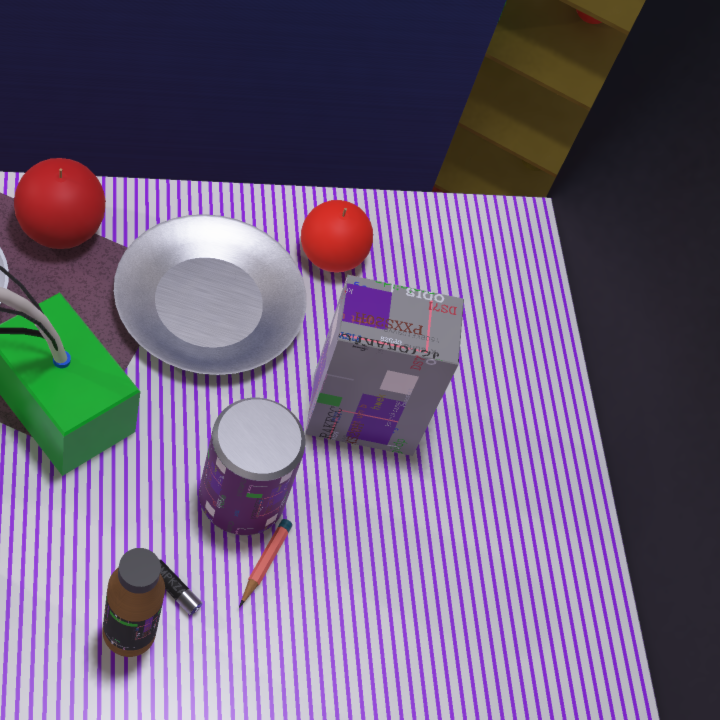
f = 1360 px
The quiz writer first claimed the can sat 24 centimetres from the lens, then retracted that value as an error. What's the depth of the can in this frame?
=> roughly 104.7 centimetres
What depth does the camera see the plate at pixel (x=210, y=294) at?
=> roughly 125.4 centimetres
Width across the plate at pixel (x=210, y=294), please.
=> roughly 17.6 centimetres
